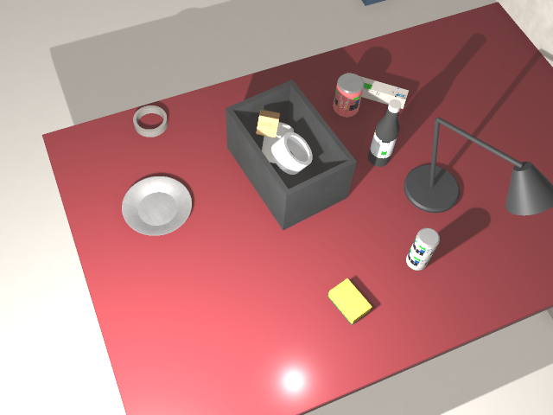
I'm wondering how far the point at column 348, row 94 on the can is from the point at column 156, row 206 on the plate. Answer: 0.6 m
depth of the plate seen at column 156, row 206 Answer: 1.67 m
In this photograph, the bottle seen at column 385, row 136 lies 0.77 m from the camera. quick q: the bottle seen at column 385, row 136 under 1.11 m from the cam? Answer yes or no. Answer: yes
